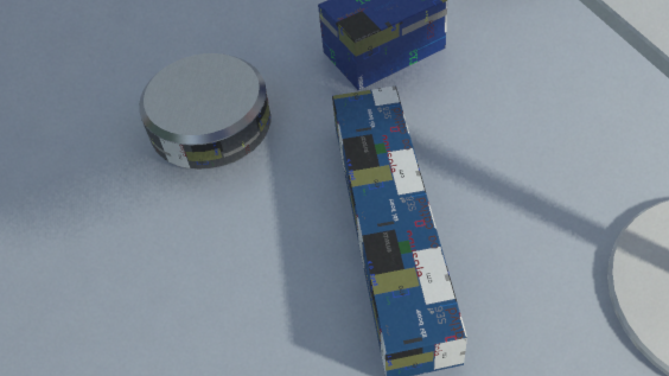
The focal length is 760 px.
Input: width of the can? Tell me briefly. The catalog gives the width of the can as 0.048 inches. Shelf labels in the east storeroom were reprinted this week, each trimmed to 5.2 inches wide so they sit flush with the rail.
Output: I think there's been a mix-up: it looks like 3.2 inches, not 0.048 inches.
